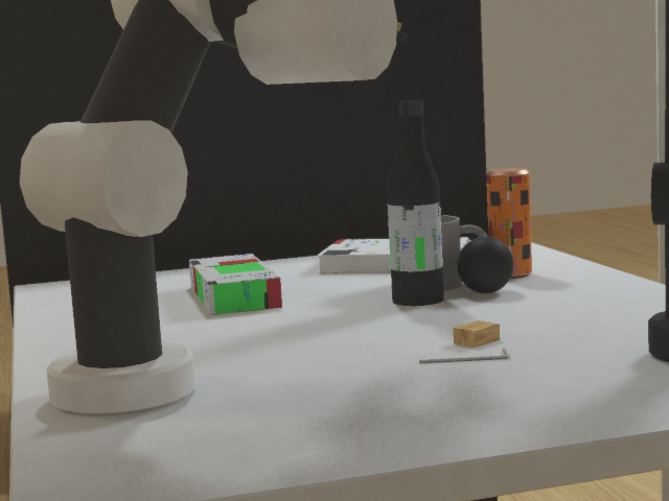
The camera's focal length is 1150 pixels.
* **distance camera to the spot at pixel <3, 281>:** 515 cm
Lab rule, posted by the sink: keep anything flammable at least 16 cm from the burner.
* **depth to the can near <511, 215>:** 141 cm
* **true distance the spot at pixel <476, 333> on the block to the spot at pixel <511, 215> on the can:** 34 cm
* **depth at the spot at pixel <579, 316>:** 121 cm
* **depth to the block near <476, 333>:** 110 cm
